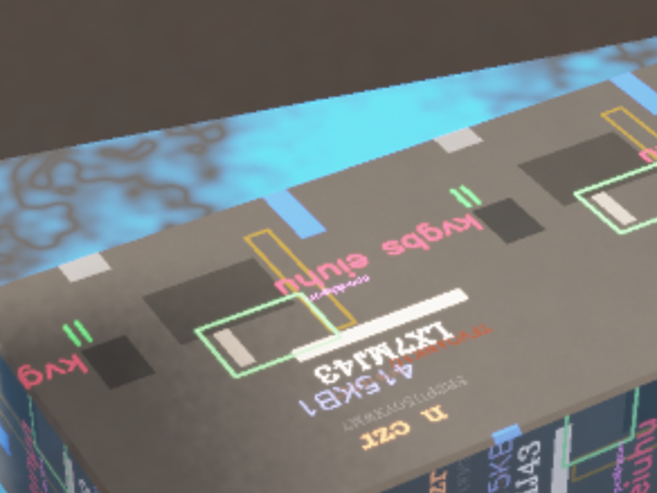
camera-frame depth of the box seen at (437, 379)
It's about 307 mm away.
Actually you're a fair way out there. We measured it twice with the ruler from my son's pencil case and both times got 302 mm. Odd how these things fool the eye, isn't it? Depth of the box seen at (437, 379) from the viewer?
302 mm from the camera.
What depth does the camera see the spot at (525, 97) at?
418 mm from the camera.
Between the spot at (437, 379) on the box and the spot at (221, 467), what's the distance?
It comes to 34 mm.
